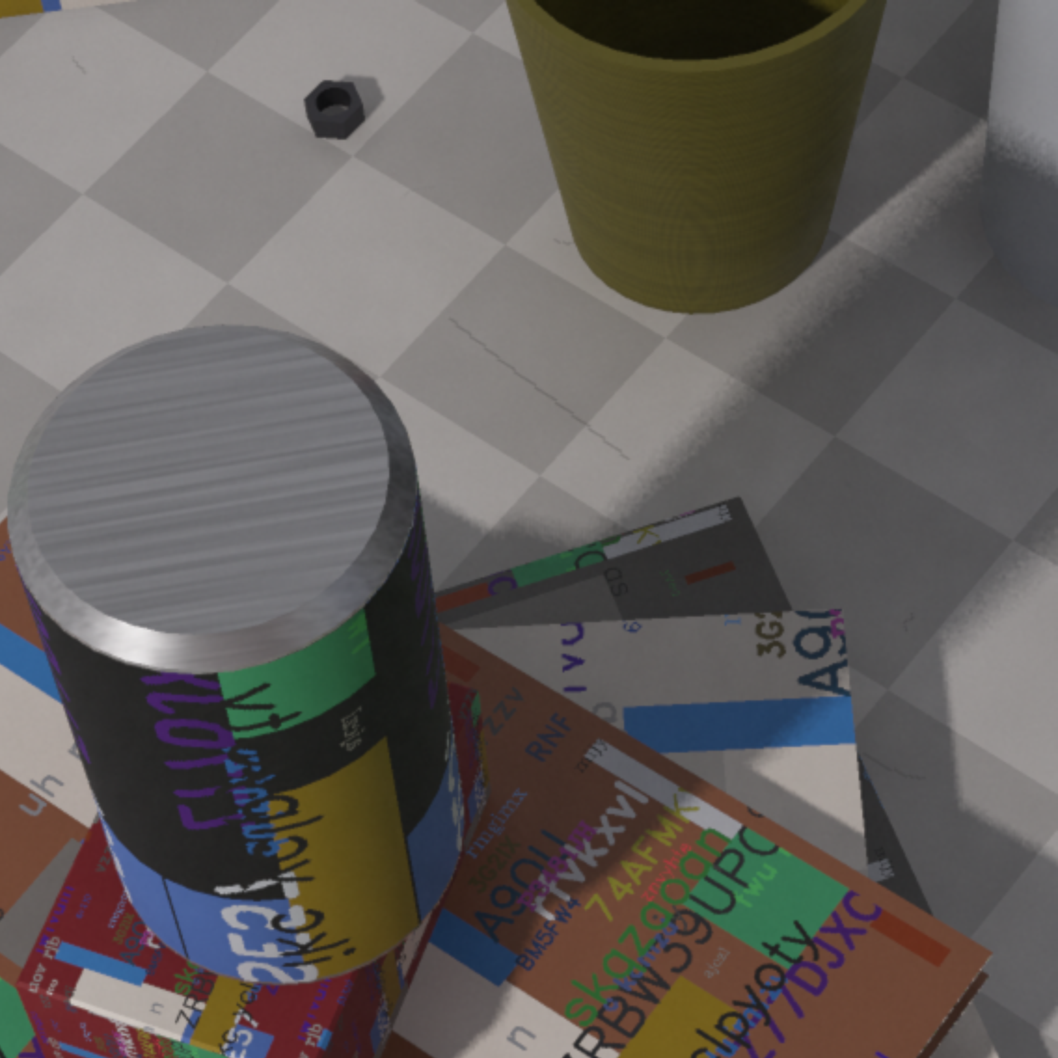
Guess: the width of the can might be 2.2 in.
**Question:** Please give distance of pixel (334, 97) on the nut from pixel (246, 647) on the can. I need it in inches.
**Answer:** 13.3 in

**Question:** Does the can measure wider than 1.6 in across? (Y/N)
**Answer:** Y

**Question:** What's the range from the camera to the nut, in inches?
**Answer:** 33 in

